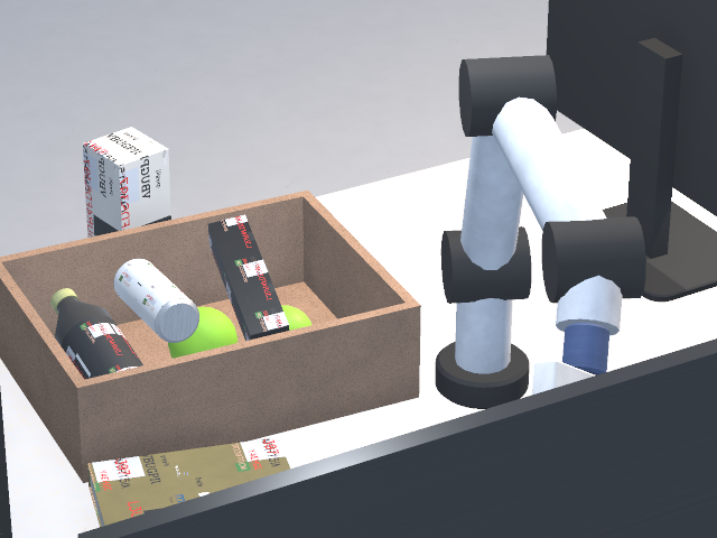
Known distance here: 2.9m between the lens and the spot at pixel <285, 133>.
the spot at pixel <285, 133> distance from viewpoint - 2.9m
